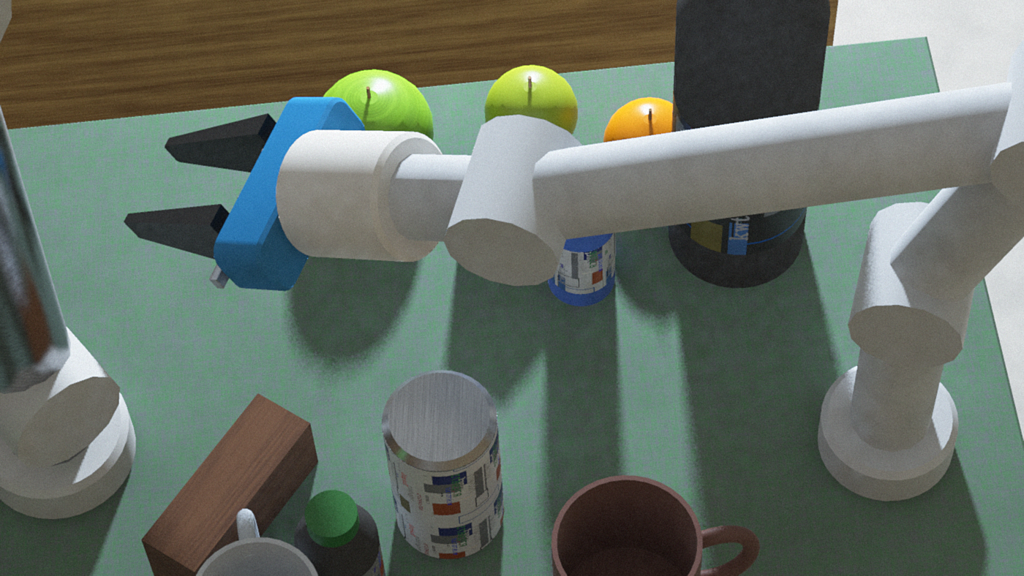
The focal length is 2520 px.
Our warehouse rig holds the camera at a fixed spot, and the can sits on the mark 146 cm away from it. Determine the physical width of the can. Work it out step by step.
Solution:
Depth ≈ 146.0 cm, as given
Endpoints: (388, 469), (500, 460)
Apparent size = √((500 - 388)² + (469 - 460)²) = 112 px
Real size = depth · apparent size / focal length = 146.0 · 112 / 2520 = 6.5 cm
